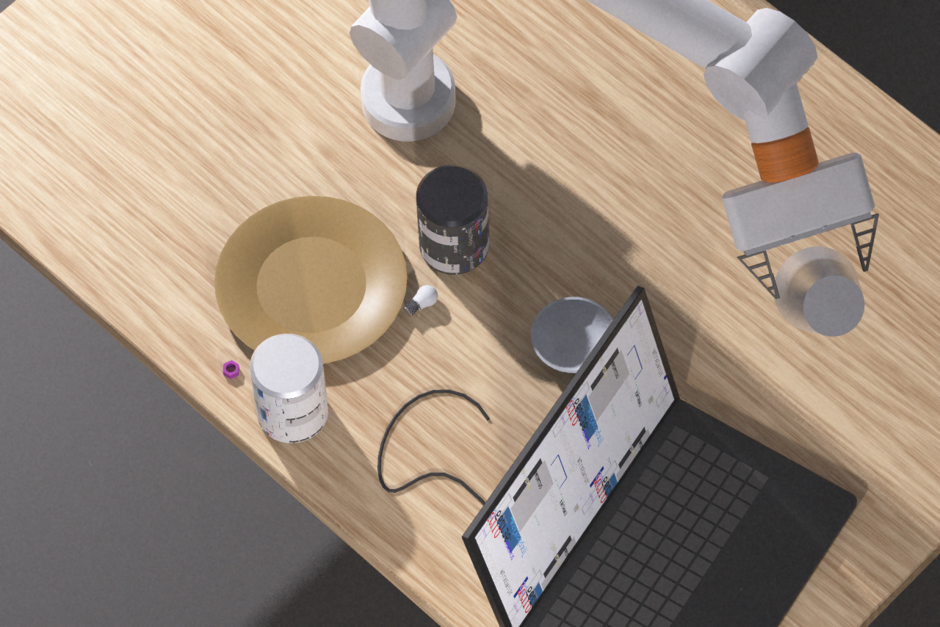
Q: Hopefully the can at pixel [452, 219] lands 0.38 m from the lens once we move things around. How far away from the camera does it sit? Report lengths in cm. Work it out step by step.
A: Real size ≈ 7.2 cm
Edge pixels: (417, 221), (487, 217)
Size in the image = √((487 − 417)² + (221 − 217)²) = 70 px
Focal length ≈ 3880 px
Depth = focal length × real size / size in the image = 3880 × 7.2 / 70 = 399.1 cm
